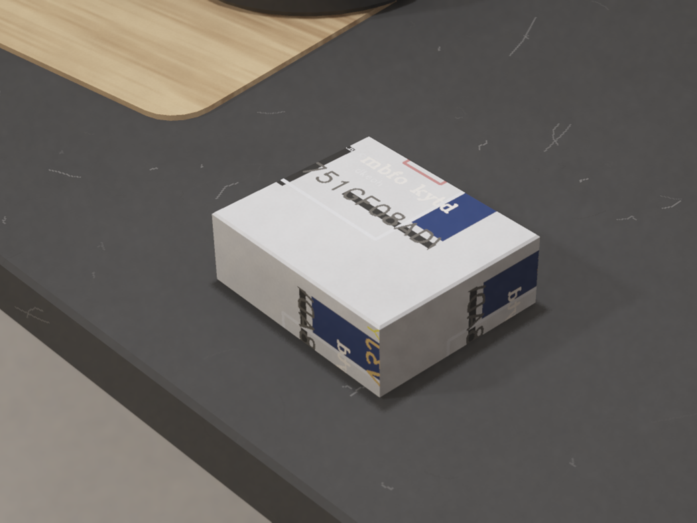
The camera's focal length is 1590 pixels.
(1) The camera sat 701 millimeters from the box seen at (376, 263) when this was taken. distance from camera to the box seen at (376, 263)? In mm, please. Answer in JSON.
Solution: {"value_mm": 701}
